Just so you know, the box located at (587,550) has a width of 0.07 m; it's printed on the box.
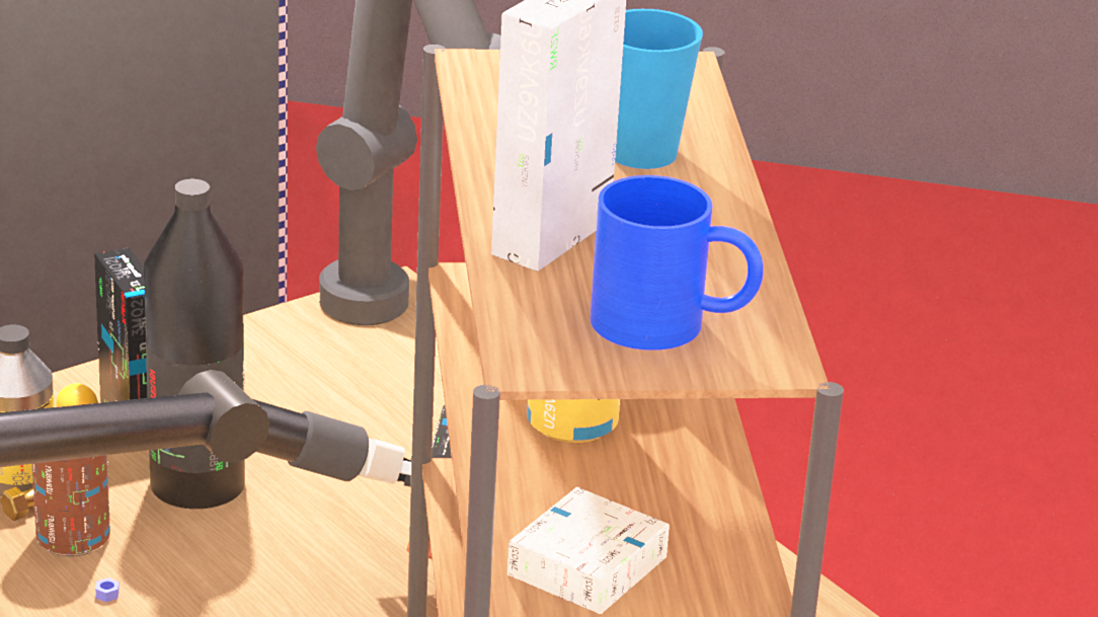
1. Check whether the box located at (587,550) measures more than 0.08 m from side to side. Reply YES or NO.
NO.
